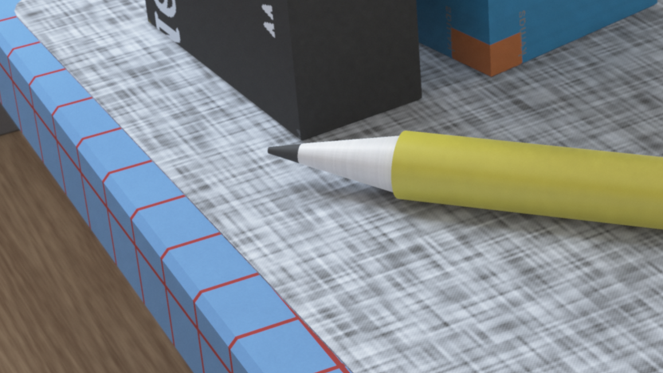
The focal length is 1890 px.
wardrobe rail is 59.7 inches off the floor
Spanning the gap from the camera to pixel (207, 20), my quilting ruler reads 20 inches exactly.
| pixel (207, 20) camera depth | 20 inches |
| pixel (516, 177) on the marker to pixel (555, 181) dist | 0.4 inches |
